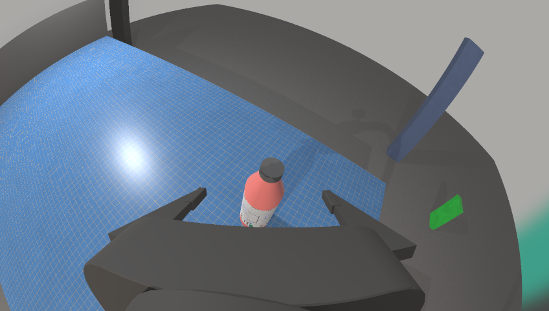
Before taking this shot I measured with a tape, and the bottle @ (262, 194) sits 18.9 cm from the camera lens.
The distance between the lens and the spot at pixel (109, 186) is 23.8 cm.
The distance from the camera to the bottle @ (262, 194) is 18.9 cm.
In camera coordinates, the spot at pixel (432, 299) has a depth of 59 cm.
